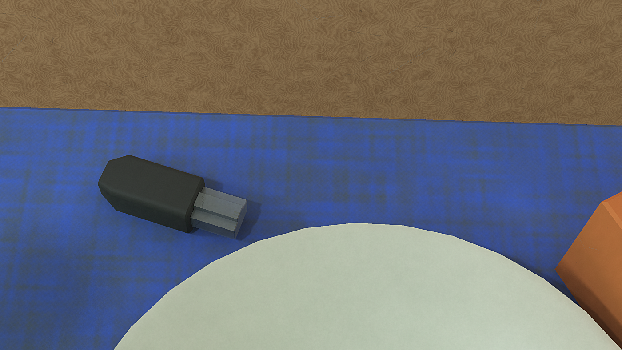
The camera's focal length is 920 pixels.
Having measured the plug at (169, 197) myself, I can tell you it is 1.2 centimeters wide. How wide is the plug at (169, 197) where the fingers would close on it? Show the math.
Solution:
Real size ≈ 1.2 cm (from the question)
So the width is 1.2 cm.
